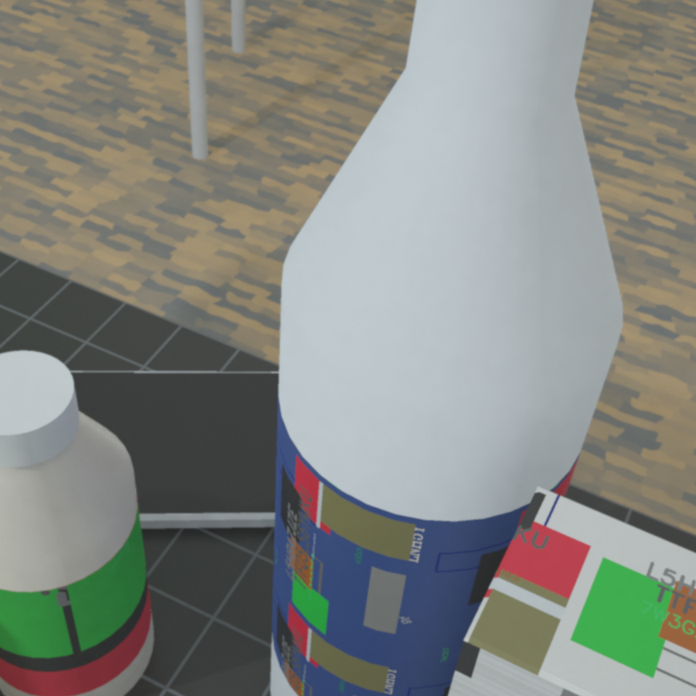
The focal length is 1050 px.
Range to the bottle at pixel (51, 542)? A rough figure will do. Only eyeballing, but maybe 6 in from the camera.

11 in

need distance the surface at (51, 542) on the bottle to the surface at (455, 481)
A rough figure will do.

5 in

